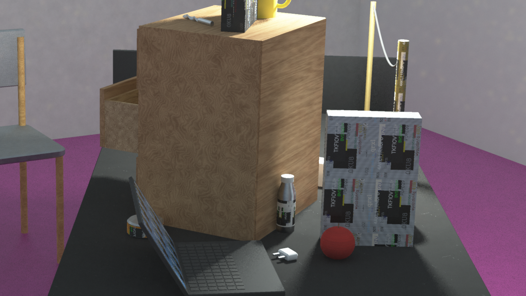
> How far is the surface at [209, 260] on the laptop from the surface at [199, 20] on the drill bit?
0.6 m
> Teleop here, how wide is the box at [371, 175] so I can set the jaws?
0.2 m
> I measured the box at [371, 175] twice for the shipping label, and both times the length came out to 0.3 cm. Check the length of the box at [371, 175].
I think there's been a mix-up: it looks like 0.3 m, not 0.3 cm.
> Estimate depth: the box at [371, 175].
2.7 m
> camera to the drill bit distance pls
2.7 m
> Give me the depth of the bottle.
2.7 m
